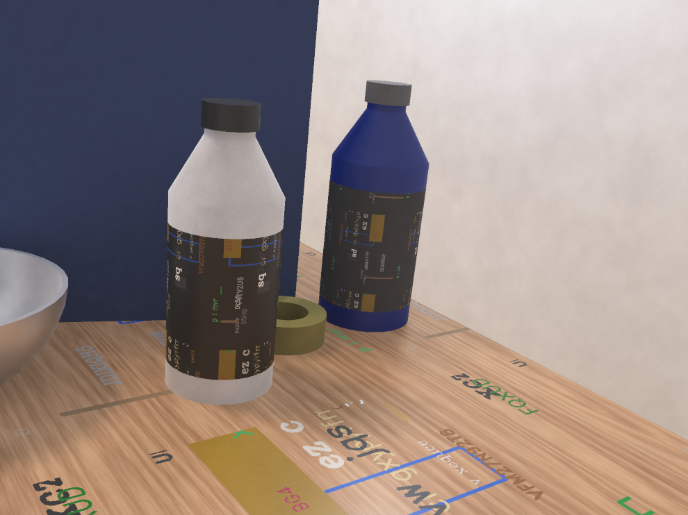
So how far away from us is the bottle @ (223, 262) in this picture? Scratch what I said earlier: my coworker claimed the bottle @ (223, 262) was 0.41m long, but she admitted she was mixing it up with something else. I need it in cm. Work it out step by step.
True size ≈ 16.0 cm
Edge pixels: (221, 404), (229, 98)
Apparent size = √((229 - 221)² + (404 - 98)²) = 306 px
Focal length ≈ 740 px
Depth = focal length × true size / apparent size = 740 × 16.0 / 306 = 38.7 cm
